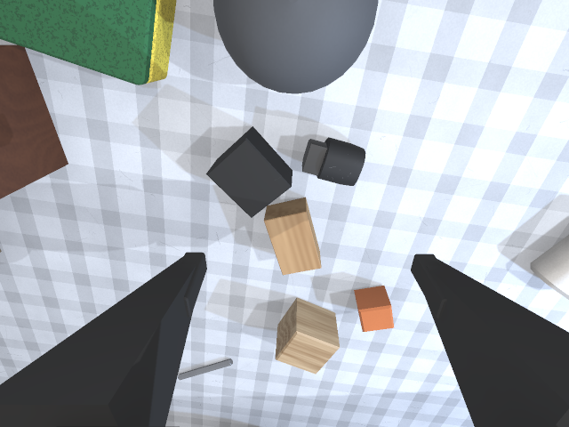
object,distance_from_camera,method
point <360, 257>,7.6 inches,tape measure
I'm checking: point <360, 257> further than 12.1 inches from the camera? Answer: No.
